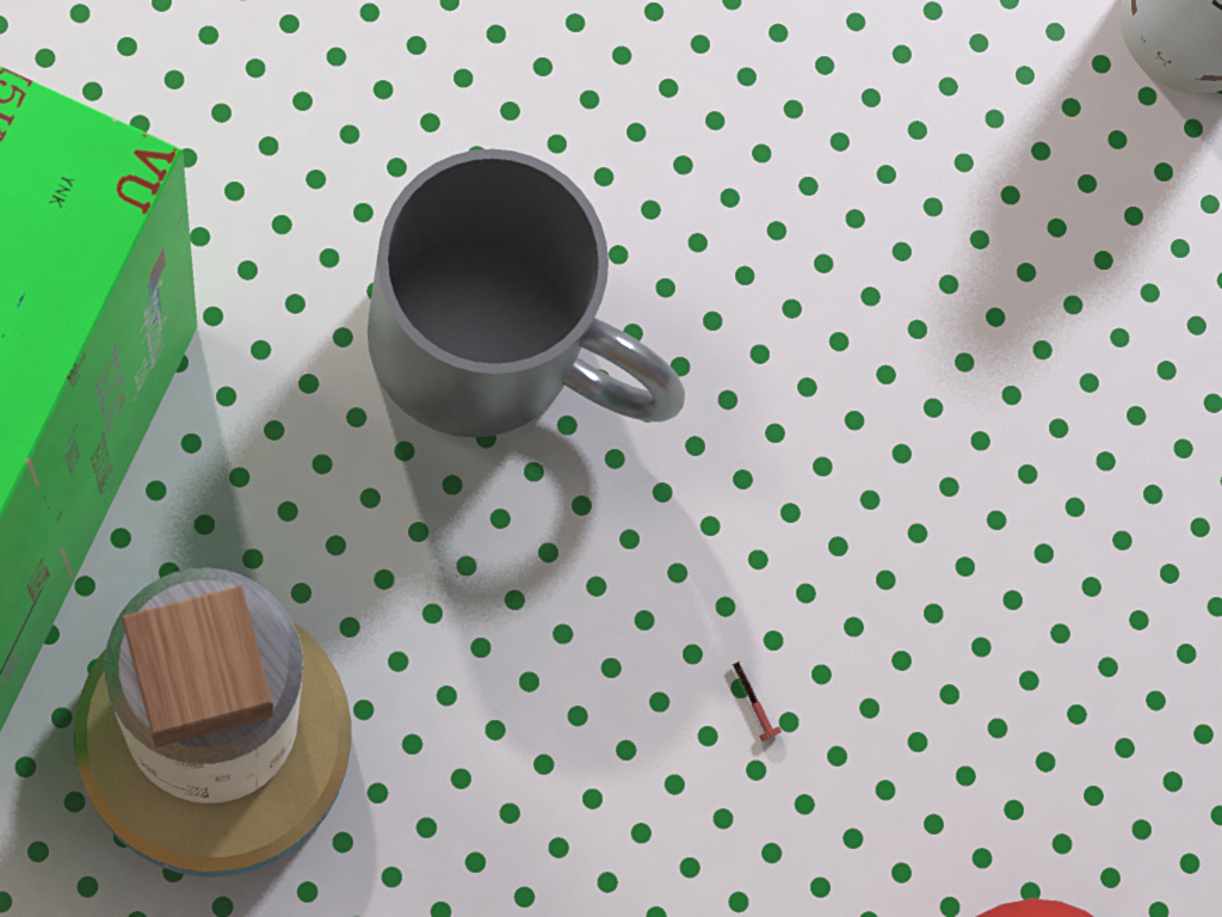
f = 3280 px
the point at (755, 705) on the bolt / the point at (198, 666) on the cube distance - 26.3 cm
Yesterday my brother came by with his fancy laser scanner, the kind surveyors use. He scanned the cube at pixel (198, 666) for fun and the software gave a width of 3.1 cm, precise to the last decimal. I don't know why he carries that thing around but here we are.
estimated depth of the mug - 106.2 cm
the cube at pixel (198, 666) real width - 3.1 cm
